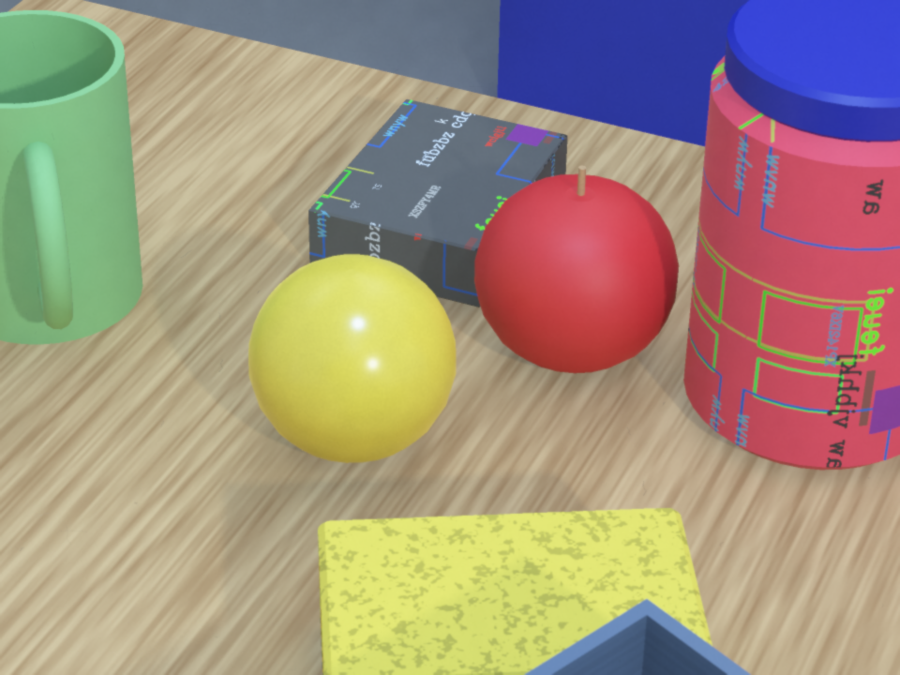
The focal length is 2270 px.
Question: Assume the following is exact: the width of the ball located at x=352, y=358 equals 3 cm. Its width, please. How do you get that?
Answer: True size = 3.0 cm, as given
There's nothing to calculate: the width is 3.0 cm.
